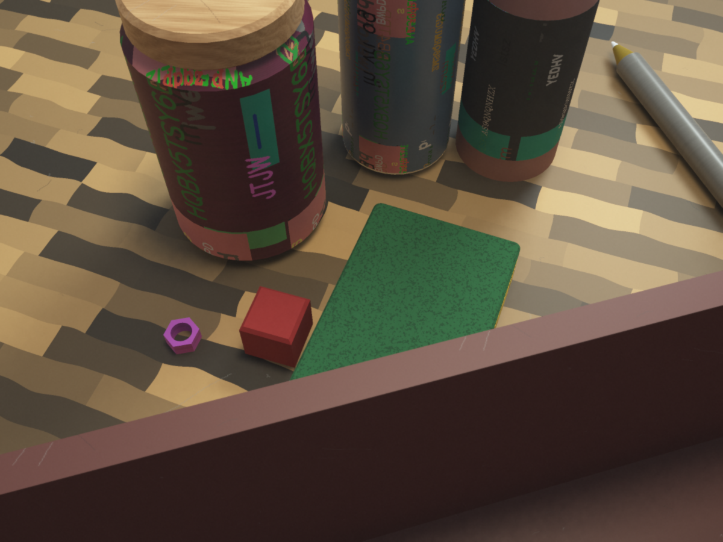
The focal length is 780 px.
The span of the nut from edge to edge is 0.6 inches.
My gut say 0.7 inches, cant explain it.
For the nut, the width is 0.6 inches.
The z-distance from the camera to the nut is 13 inches.
